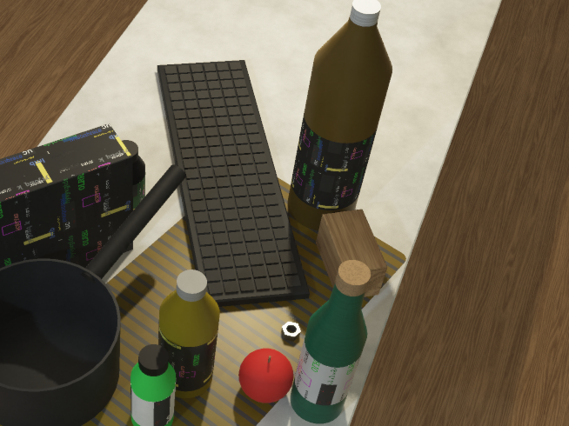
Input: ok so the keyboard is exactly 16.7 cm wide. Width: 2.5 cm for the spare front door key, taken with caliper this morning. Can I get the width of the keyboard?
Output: 16.7 cm
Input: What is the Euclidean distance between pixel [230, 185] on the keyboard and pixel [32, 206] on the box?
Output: approx. 38.5 cm
